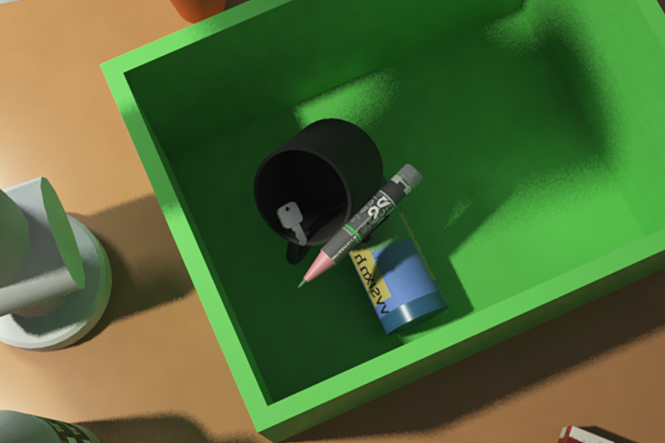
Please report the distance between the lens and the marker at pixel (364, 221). 82.9 centimeters
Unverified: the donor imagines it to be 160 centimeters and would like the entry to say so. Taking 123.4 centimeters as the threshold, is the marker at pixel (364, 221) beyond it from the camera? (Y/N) N
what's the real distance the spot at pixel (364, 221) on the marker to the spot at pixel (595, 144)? 28.6 centimeters
